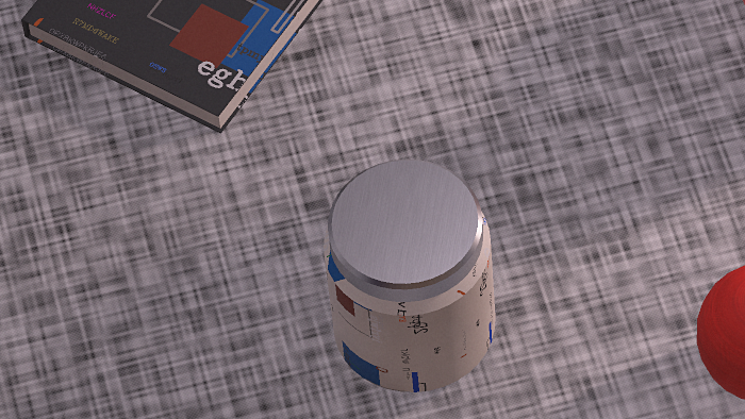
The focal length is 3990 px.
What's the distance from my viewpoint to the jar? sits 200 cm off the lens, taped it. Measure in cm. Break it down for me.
Distance ≈ 200.0 cm (from the question)
Answer: 200.0 cm
